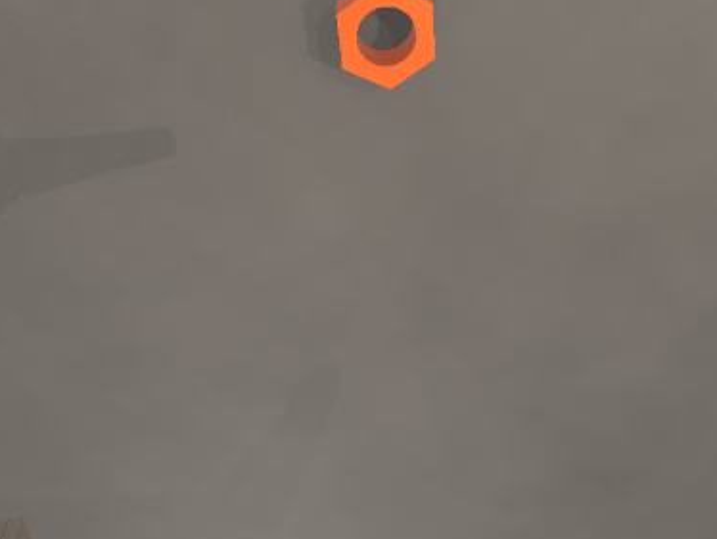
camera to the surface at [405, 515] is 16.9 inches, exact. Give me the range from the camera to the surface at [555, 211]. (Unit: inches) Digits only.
13.2
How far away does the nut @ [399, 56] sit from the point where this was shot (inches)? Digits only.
11.3
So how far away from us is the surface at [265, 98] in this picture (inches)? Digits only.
12.1
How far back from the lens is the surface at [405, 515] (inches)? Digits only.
16.9
